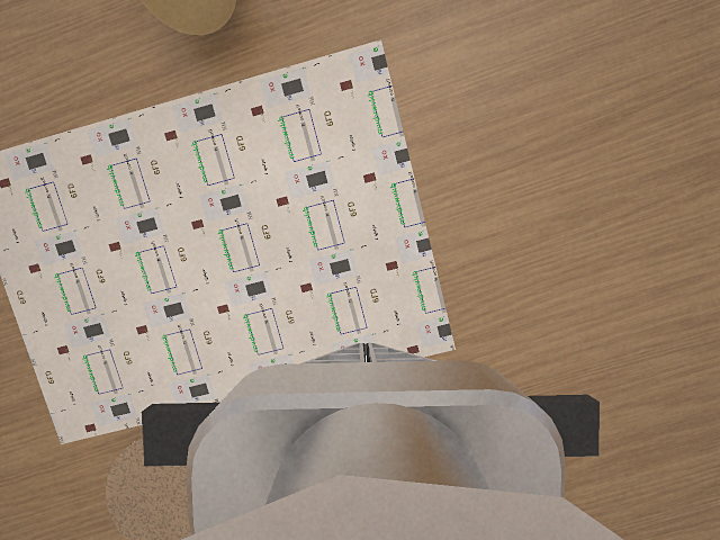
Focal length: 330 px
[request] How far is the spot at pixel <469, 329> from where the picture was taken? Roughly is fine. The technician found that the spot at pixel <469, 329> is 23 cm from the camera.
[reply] You said it's 23 cm.
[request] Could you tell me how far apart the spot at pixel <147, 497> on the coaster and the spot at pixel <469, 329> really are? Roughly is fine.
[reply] It comes to 26 cm.
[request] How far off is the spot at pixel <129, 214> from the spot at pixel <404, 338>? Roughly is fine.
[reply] It comes to 21 cm.
